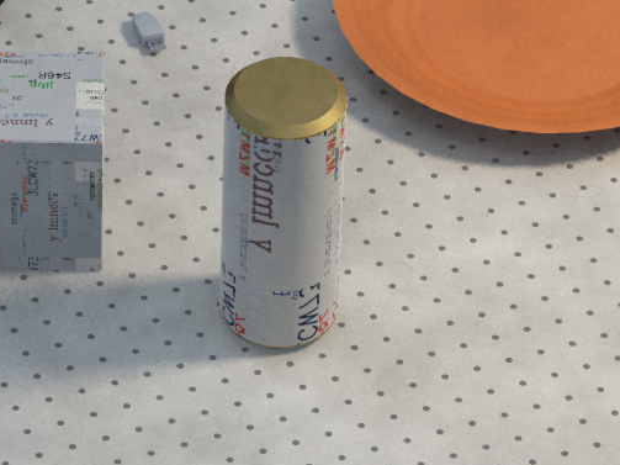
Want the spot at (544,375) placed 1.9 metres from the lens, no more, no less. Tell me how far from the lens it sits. 2.29 metres
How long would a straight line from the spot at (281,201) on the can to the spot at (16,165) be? 0.13 metres
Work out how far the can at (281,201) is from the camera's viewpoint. 2.23 metres
